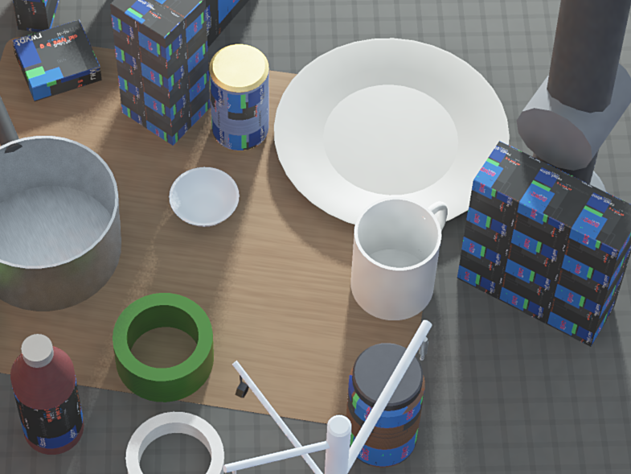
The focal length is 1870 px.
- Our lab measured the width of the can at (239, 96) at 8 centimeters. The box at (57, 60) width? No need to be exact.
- 11 centimeters.
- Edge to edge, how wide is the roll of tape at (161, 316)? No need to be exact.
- 13 centimeters.
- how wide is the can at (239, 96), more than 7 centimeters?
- Yes.
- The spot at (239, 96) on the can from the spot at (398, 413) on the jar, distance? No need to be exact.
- 53 centimeters.
